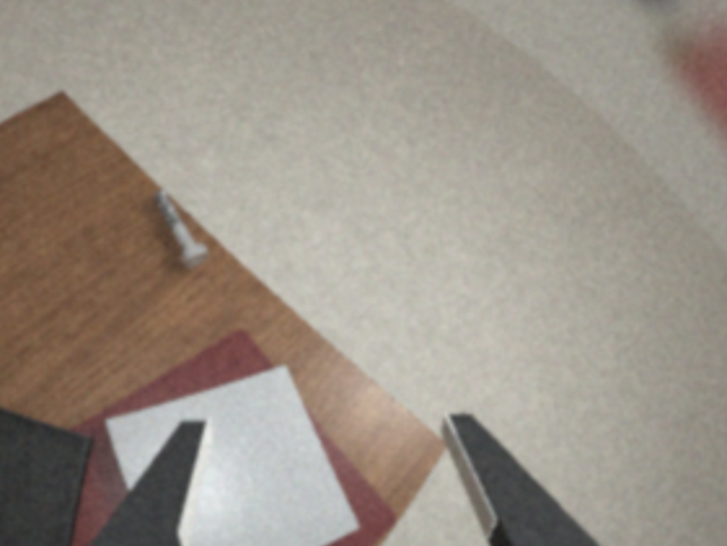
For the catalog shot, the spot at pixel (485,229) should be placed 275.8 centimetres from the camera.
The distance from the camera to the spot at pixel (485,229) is 214.5 centimetres.
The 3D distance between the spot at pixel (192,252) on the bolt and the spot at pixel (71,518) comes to 28.7 centimetres.
